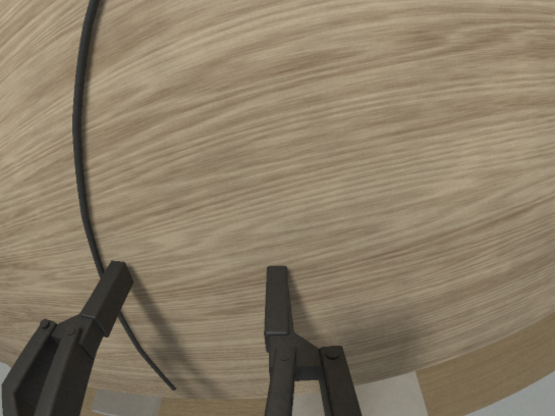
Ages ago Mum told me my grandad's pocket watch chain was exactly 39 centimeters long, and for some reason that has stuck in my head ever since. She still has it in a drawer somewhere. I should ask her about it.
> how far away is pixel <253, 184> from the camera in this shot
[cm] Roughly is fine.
around 11 centimeters
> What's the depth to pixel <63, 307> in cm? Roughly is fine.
around 15 centimeters
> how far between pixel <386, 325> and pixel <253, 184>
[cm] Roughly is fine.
around 11 centimeters
